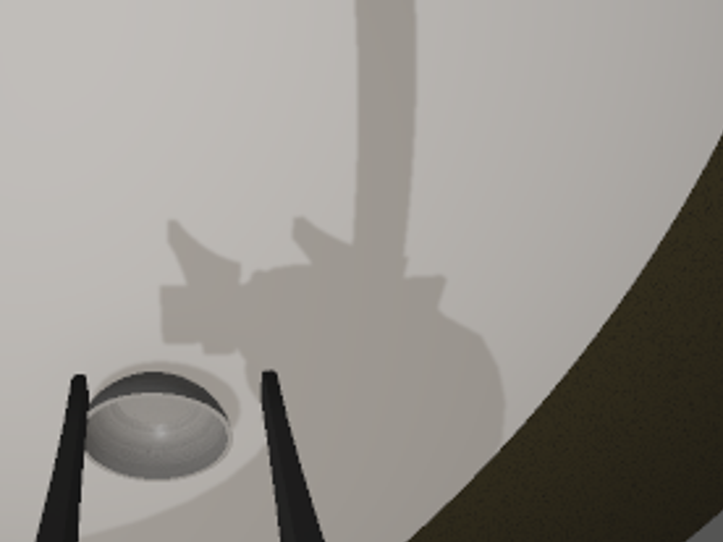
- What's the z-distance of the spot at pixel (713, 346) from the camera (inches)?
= 82.2
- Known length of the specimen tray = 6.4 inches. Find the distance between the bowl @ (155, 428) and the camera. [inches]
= 13.1
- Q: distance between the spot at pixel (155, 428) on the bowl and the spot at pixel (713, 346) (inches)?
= 91.8
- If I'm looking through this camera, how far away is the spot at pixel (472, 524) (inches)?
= 95.8
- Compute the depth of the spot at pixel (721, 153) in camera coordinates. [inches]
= 57.4
